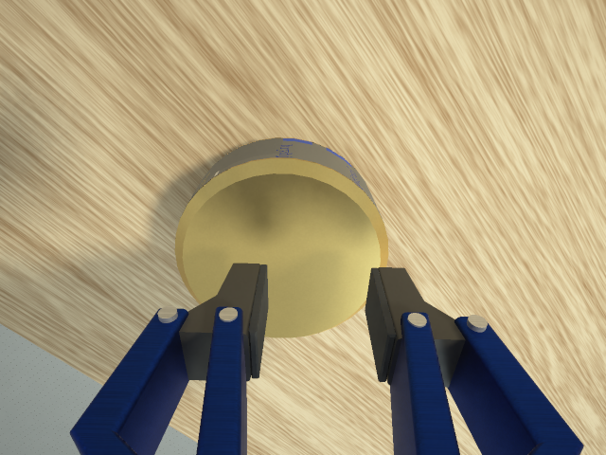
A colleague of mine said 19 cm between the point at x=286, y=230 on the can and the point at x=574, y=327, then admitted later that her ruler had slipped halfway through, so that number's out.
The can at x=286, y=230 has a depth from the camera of 13.6 cm.
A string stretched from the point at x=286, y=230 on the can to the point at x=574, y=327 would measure 18.6 cm.
